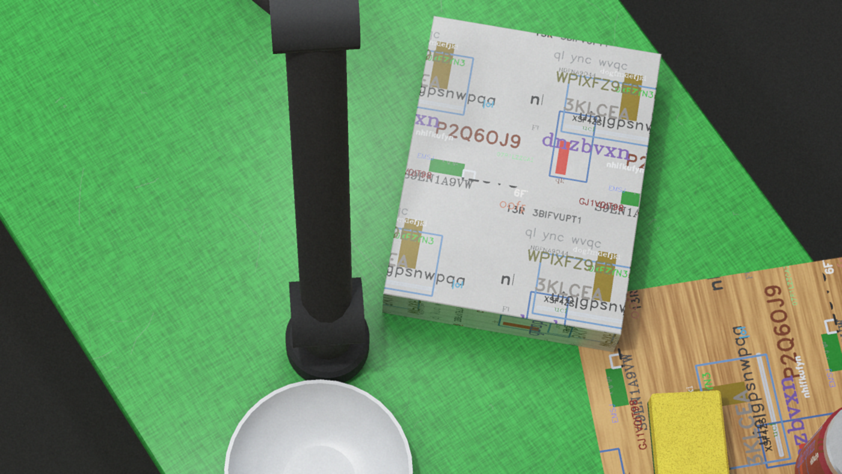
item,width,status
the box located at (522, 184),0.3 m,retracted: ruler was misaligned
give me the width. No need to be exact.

0.2 m

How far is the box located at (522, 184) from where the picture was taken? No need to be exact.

1.9 m

